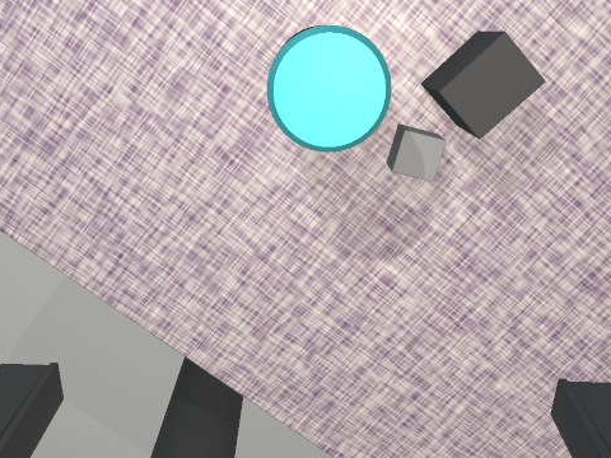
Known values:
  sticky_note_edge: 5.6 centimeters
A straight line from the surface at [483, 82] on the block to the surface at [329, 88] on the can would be 11.2 centimeters long.
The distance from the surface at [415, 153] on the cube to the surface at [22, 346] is 130.9 centimeters.
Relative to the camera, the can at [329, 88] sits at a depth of 36.9 centimeters.
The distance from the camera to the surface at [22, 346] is 148.3 centimeters.
